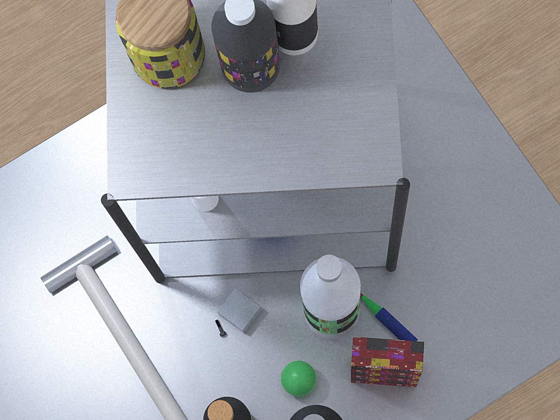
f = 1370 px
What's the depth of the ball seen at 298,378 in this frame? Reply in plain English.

1.82 m, roughly.

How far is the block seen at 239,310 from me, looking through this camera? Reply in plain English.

The camera is 1.88 m from the block seen at 239,310.

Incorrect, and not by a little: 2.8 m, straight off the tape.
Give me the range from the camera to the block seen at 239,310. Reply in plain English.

The camera is 2.8 m from the block seen at 239,310.

